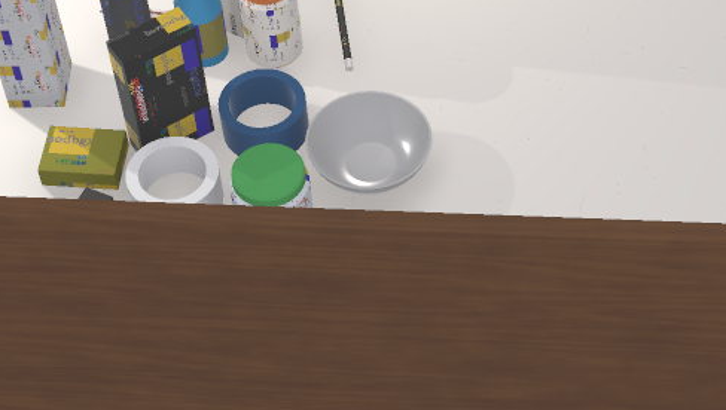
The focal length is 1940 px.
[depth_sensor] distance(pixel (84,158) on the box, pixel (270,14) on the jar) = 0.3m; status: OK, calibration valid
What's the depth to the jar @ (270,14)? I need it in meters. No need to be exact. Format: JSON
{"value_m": 2.5}
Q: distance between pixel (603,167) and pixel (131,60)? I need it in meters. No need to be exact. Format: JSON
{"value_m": 0.6}
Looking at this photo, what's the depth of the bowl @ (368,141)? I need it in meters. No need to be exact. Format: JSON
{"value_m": 2.5}
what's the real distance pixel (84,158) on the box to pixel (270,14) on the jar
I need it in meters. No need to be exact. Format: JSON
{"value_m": 0.3}
